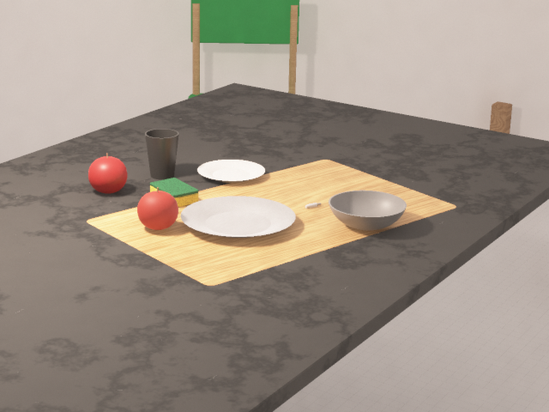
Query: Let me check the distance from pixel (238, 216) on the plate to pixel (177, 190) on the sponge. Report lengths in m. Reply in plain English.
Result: Measured in 3D, the distance from pixel (238, 216) on the plate to pixel (177, 190) on the sponge is 0.15 metres.
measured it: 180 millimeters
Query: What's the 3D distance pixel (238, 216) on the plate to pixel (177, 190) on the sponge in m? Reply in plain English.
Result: The vector from pixel (238, 216) on the plate to pixel (177, 190) on the sponge has a length of 0.18 metres.
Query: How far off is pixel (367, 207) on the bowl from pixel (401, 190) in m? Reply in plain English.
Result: Measured point to point, pixel (367, 207) on the bowl and pixel (401, 190) are 0.2 metres apart.
